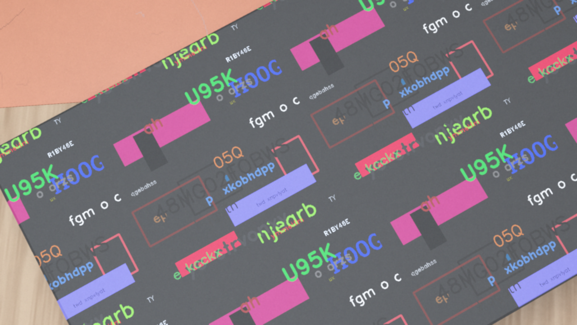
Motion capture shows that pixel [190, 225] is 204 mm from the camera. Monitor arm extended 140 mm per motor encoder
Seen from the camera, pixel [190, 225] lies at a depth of 204 mm.
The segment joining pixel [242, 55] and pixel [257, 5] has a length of 45 mm.
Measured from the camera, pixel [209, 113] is 209 mm away.
